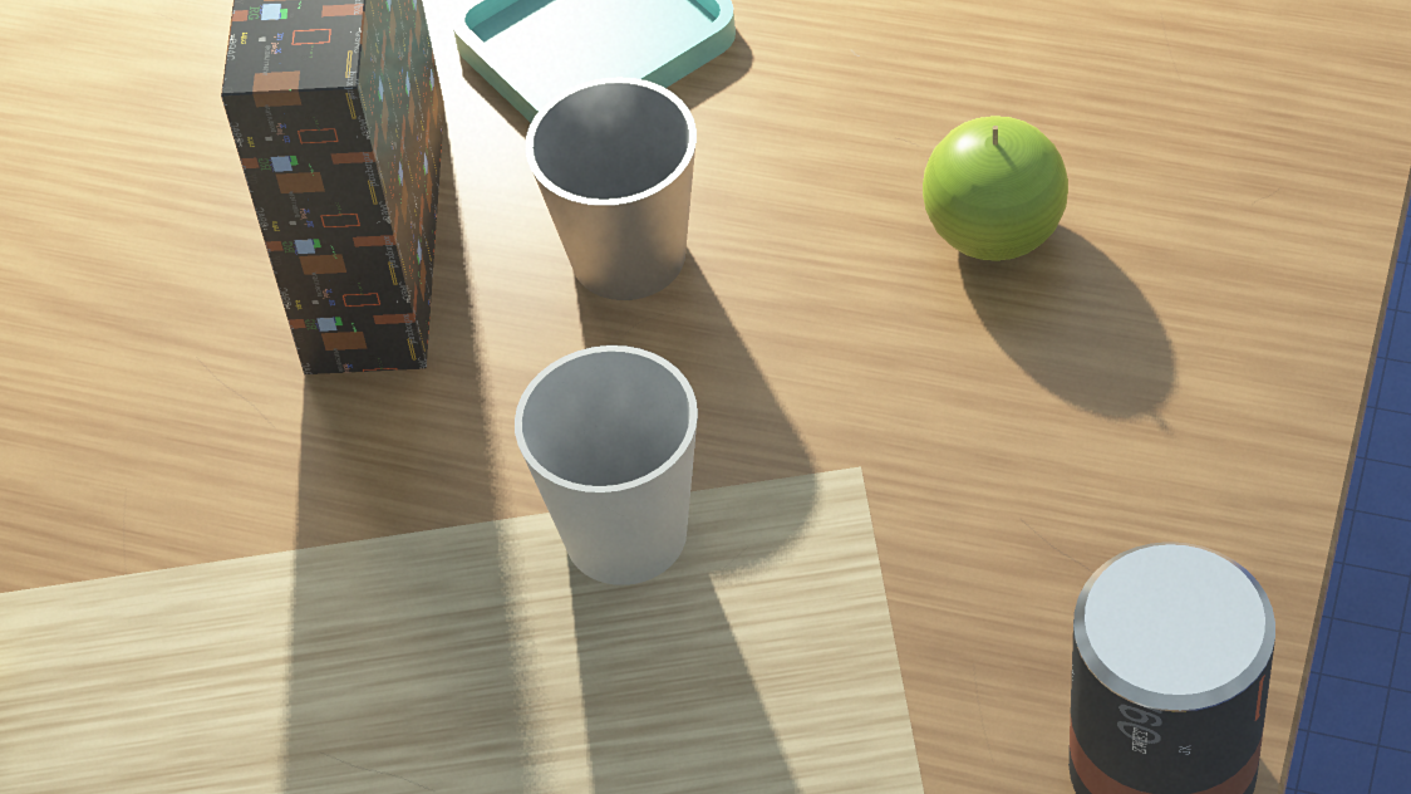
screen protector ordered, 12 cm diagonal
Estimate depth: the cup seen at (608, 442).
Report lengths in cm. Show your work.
True size ~ 9.8 cm
Endpoints: (575, 352), (672, 563)
Apparent size = sqrt((672 - 575)**2 + (563 - 352)**2) = 232 px
Focal length ~ 3030 px
Depth = focal length * true size / apparent size = 3030 * 9.8 / 232 = 128.0 cm
